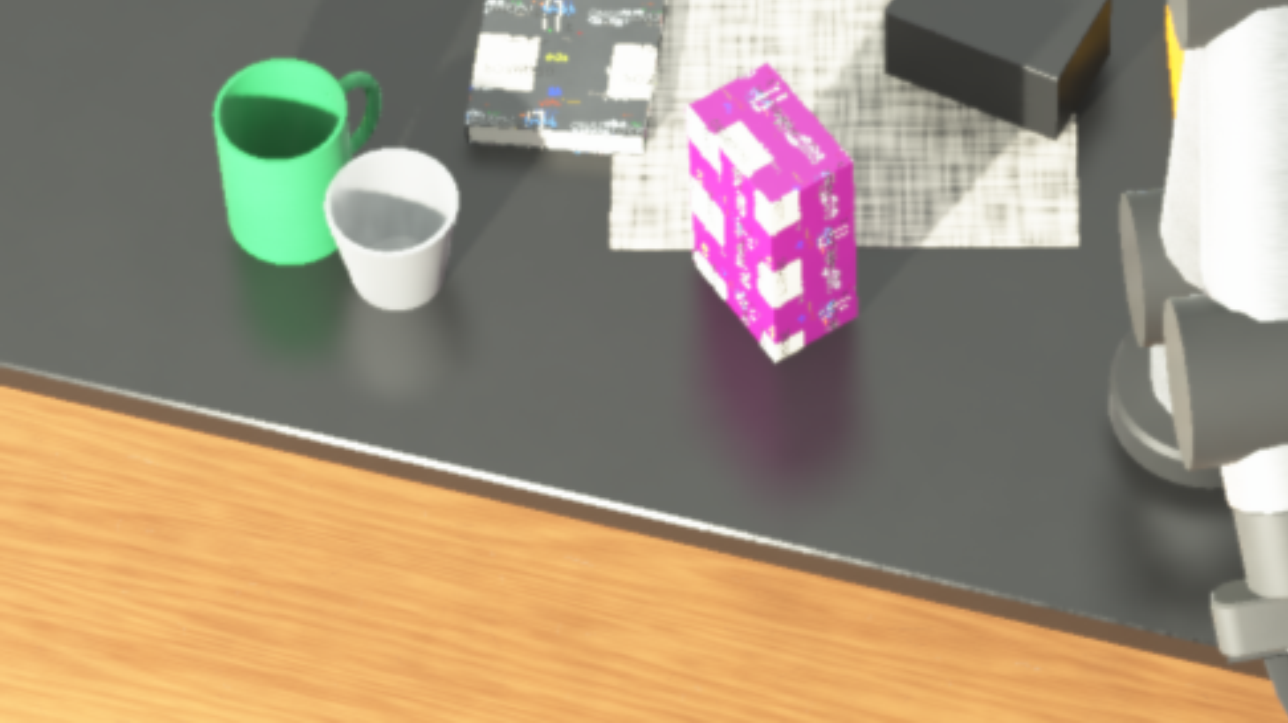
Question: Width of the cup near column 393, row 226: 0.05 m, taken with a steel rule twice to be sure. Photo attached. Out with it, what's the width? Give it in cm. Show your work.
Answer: True span = 5.0 cm, as given
So the width is 5.0 cm.
